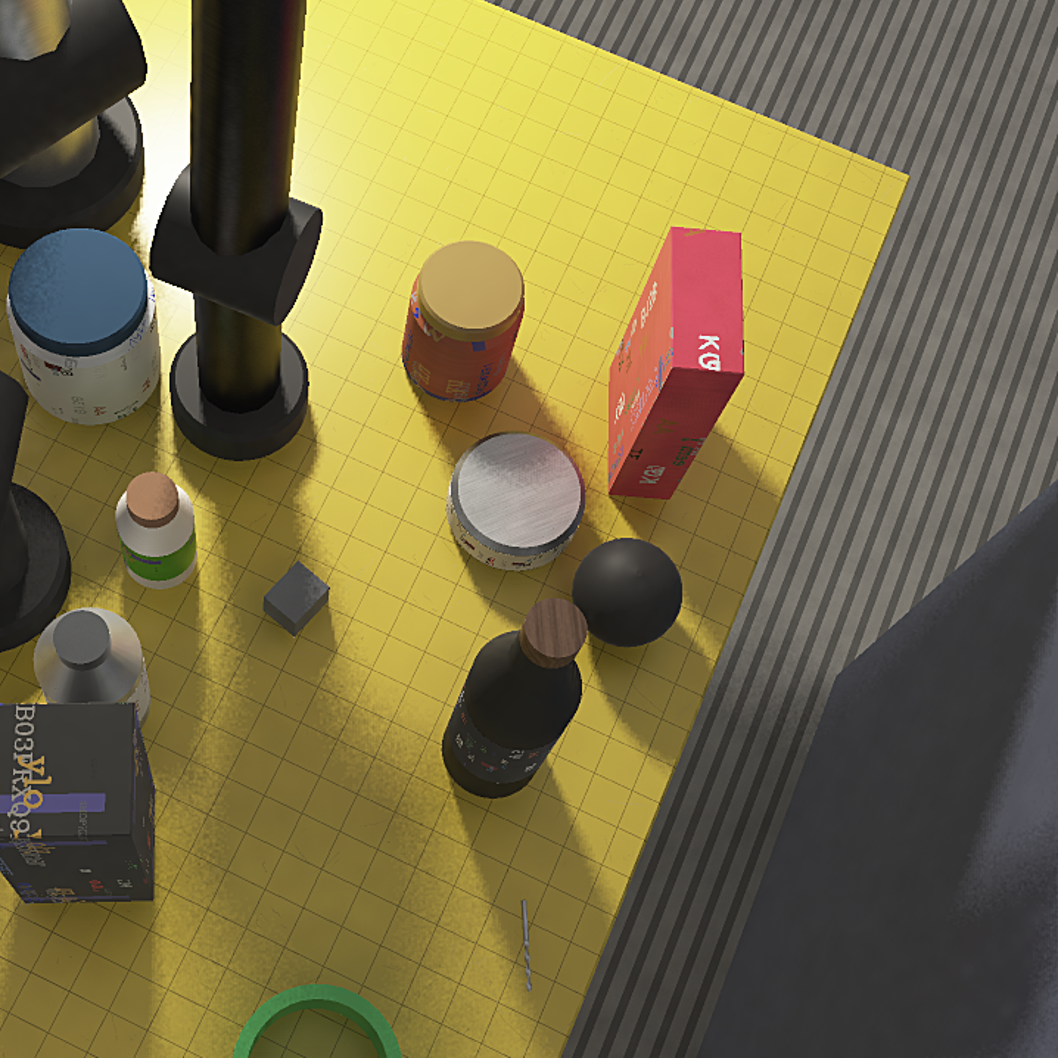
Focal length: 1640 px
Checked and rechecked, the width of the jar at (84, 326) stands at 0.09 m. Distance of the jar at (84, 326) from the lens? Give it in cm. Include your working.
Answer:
Actual size ≈ 9.0 cm (as stated)
Opposite edges: (15, 340), (155, 312)
Apparent size = √((155 - 15)² + (340 - 312)²) = 143 px
Distance = focal length · actual size / apparent size = 1640 · 9.0 / 143 = 103.2 cm
